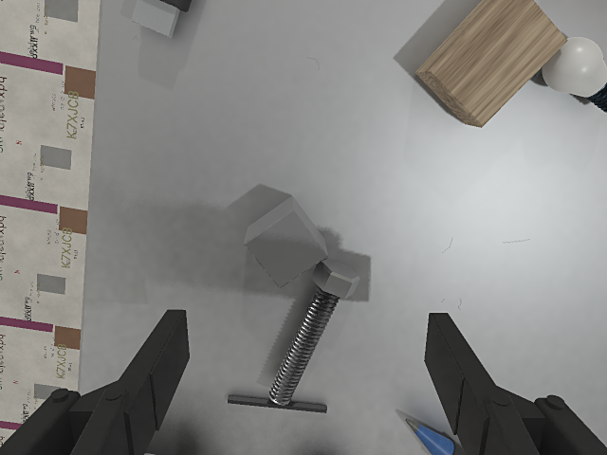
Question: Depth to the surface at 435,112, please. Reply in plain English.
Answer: The depth of the surface at 435,112 is 20.3 cm.

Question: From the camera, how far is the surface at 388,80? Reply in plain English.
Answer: Relative to the camera, the surface at 388,80 sits at a depth of 19.8 cm.

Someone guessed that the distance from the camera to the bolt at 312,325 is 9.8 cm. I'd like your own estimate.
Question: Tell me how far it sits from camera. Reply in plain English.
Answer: The bolt at 312,325 sits 21.5 cm from the camera.

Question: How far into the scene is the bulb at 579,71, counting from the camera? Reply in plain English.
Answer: The camera sees the bulb at 579,71 at a depth of 17.9 cm.

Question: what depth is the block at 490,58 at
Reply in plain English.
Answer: The distance from the camera to the block at 490,58 is 17.8 cm.

